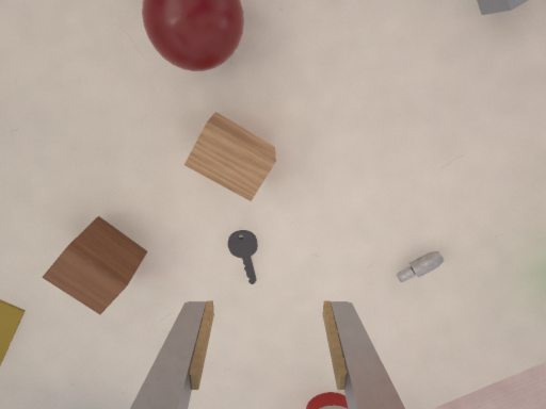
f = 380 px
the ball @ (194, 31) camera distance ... 19.3 centimeters
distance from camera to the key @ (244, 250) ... 30.2 centimeters
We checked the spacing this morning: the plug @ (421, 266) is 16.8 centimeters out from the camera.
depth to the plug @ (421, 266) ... 16.8 centimeters
